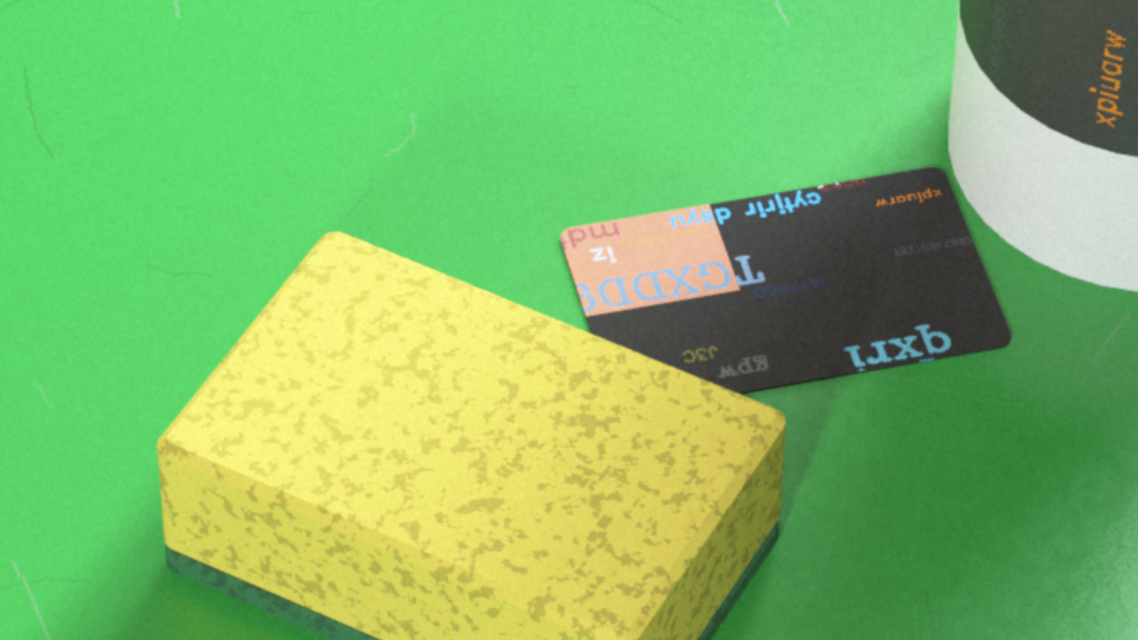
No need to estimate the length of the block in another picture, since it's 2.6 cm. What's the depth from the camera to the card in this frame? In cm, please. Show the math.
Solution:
True size ~ 8.6 cm
Edges: (588, 322), (979, 256)
Size in pixels = sqrt((979 - 588)**2 + (322 - 256)**2) = 397 px
Focal length ~ 5030 px
Distance from the camera = focal length * true size / size in pixels = 5030 * 8.6 / 397 = 109.0 cm
